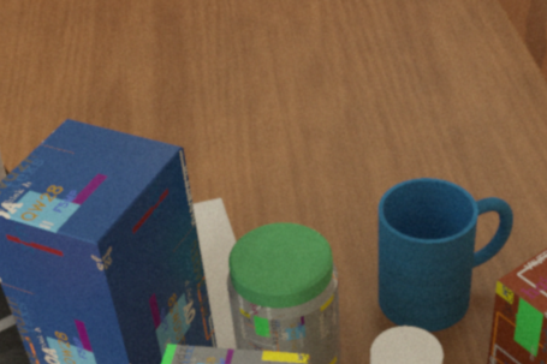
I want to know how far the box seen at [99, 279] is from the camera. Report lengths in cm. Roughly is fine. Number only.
44

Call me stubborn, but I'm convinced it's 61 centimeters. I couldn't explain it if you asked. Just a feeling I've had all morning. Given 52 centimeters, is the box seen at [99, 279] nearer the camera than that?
Yes.

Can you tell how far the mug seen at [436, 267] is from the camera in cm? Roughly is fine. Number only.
61

